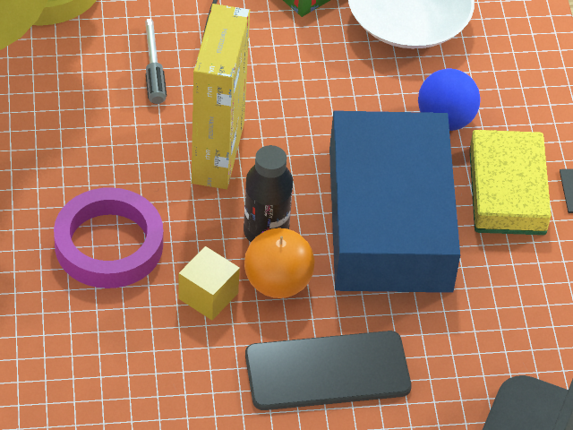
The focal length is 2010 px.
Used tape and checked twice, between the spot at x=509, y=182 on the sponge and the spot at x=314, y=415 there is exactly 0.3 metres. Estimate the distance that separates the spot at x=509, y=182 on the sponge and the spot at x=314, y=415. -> Using the given value, 0.3 metres.
